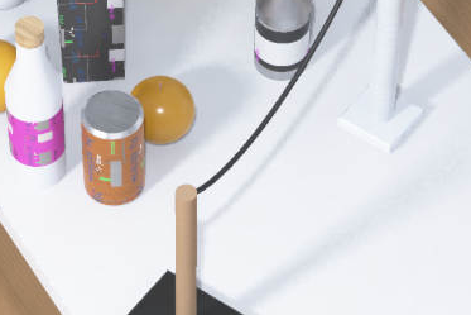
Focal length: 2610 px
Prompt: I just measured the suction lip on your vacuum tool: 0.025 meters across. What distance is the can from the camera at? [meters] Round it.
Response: 2.7 meters

